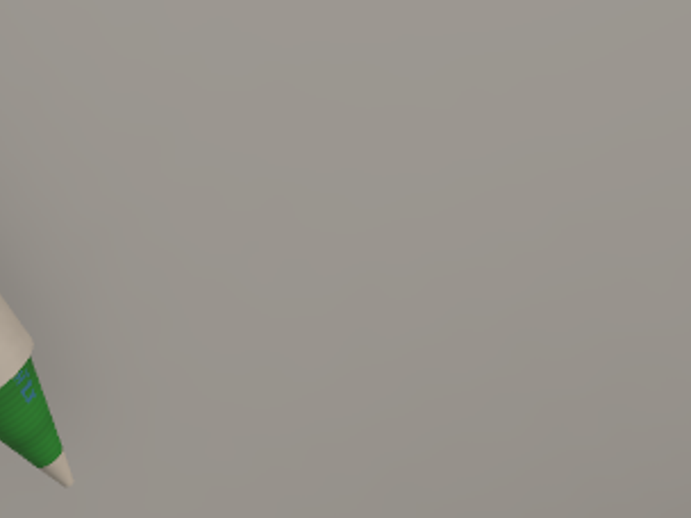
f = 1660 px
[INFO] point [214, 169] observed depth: 11 cm
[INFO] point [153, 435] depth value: 12 cm
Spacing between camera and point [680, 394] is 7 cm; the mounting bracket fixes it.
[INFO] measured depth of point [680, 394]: 7 cm
